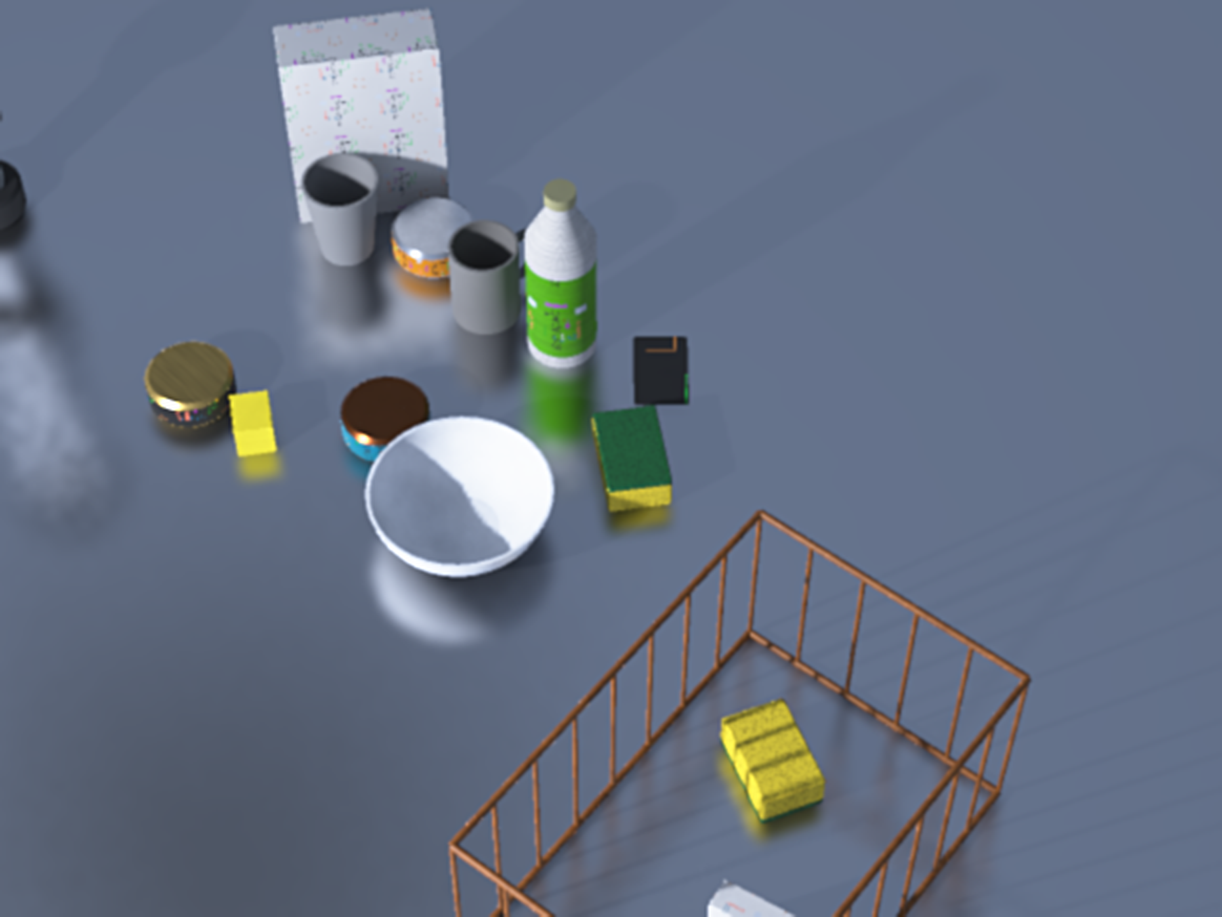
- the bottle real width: 0.07 m
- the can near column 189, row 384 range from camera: 2.31 m
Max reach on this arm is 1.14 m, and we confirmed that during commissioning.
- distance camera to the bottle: 2.27 m
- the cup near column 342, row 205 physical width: 0.07 m
